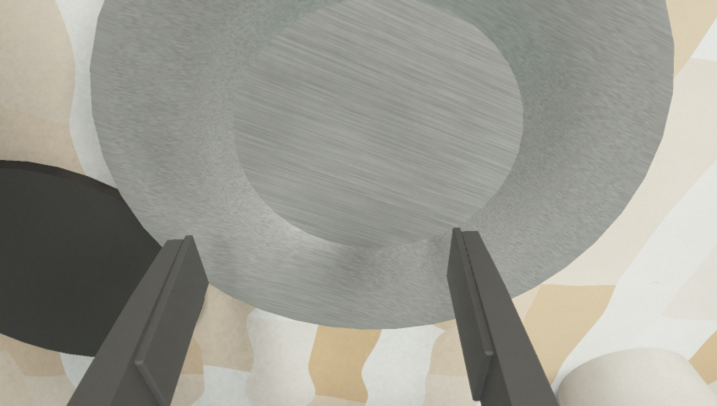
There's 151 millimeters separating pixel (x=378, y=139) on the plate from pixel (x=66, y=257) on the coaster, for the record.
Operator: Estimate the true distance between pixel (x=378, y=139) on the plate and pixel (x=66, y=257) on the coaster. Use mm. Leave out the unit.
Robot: 151
